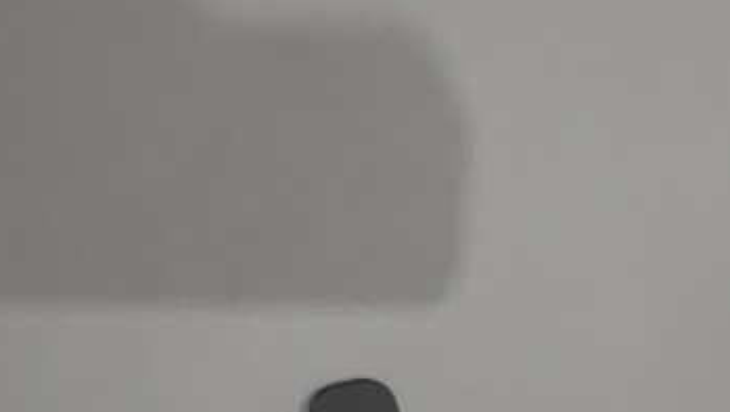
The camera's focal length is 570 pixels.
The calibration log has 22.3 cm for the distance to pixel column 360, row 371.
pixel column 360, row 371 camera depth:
22.3 cm
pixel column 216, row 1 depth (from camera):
19.8 cm
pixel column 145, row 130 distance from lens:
20.1 cm
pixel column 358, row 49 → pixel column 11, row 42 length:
12.3 cm
